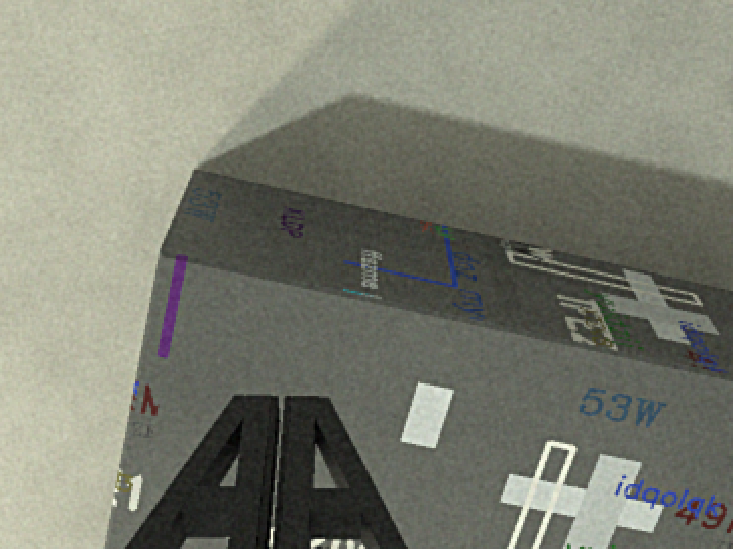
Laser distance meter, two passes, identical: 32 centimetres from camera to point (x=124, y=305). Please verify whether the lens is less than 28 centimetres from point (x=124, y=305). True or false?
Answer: False.
